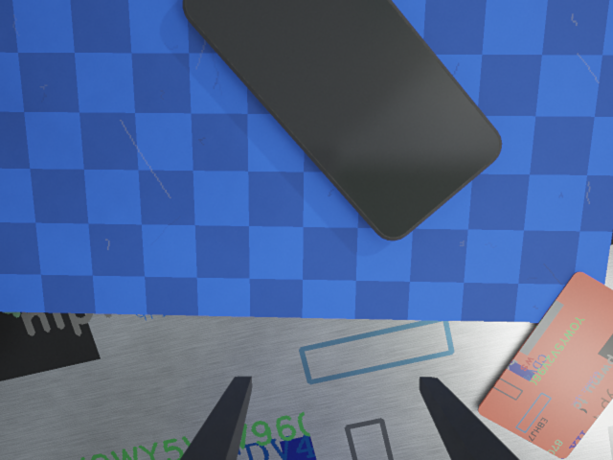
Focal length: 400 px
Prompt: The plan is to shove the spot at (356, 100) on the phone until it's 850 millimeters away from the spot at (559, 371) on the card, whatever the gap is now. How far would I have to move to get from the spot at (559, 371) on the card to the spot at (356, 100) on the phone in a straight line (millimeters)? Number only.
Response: 164

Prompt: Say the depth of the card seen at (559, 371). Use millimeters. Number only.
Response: 196

